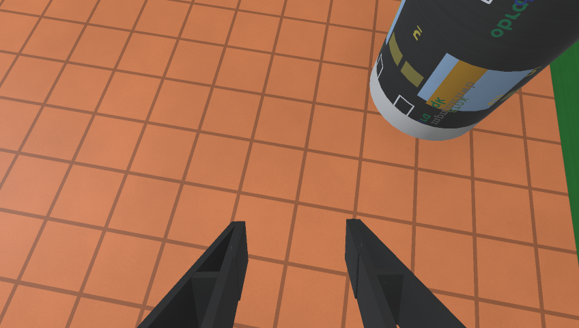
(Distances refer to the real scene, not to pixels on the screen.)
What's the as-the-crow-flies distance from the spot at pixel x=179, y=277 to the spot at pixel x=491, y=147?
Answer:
17.9 cm
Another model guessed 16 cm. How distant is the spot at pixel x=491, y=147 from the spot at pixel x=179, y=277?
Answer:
17.9 cm
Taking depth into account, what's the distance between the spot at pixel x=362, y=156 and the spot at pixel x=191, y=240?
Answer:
9.9 cm
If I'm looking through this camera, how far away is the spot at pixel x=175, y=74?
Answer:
19.1 cm
